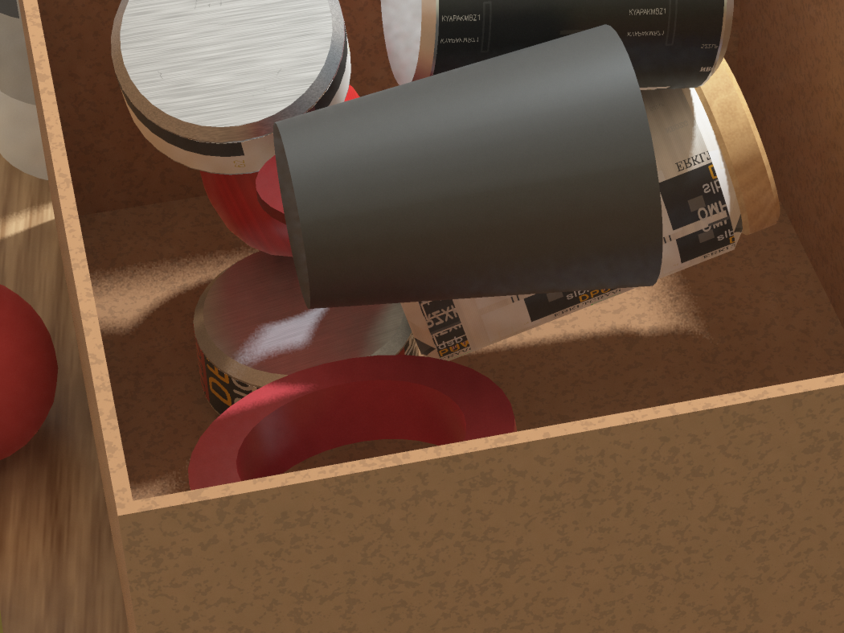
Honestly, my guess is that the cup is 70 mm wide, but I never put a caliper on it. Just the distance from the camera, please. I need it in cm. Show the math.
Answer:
True size ~ 7.3 cm
Edges: (448, 71), (489, 296)
Apparent size = sqrt((489 - 448)**2 + (296 - 71)**2) = 229 px
Focal length ~ 2720 px
Distance from the camera = focal length * true size / apparent size = 2720 * 7.3 / 229 = 86.7 cm
